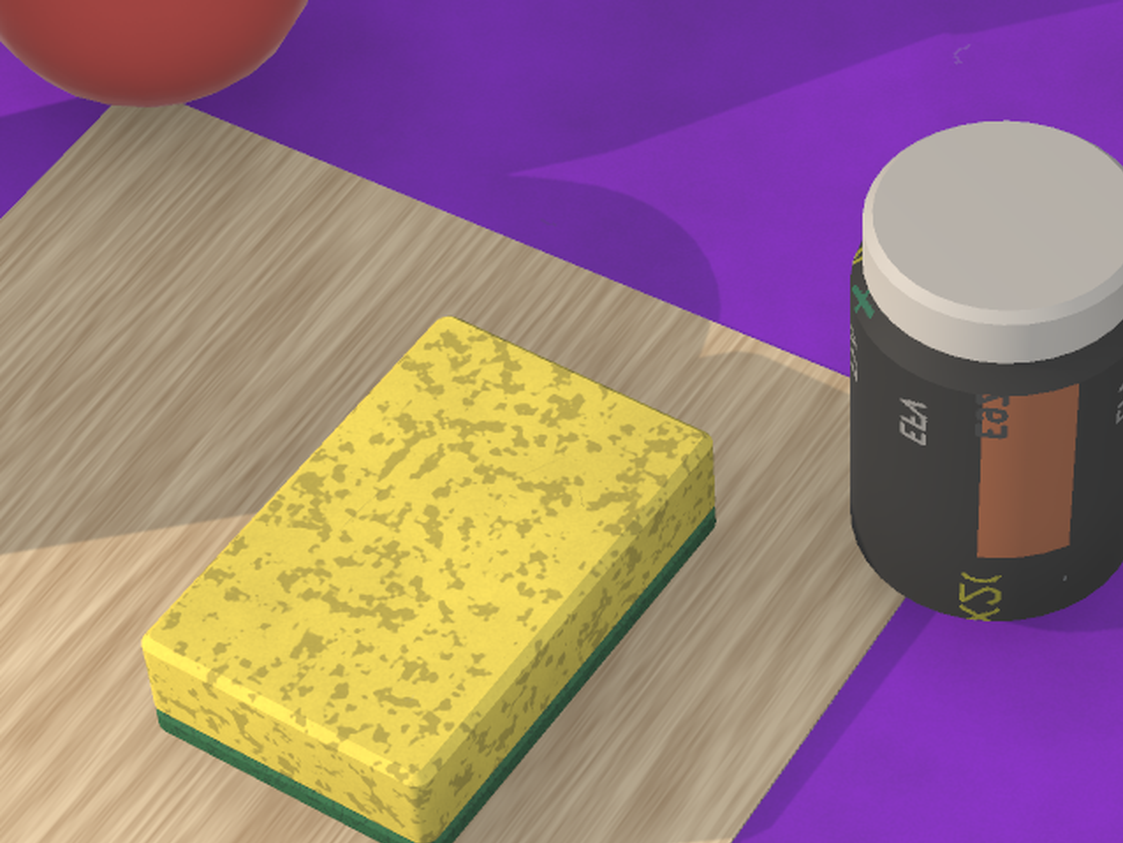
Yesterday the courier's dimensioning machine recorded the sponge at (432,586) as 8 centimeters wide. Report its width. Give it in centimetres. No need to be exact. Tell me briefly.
8 centimeters
